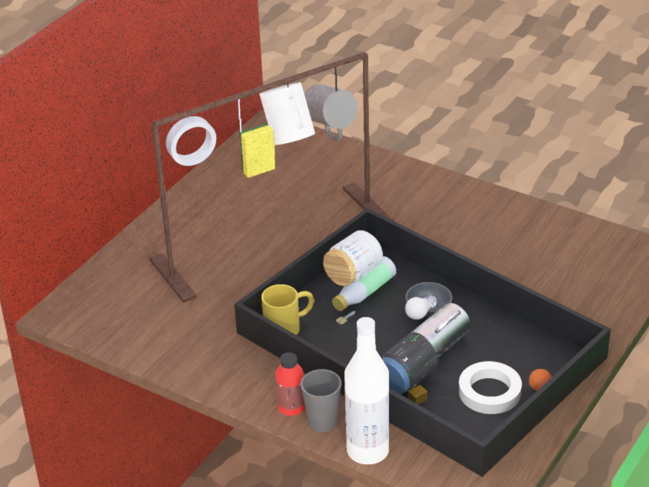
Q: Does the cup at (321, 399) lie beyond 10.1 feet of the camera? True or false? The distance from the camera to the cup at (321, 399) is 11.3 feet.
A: True.
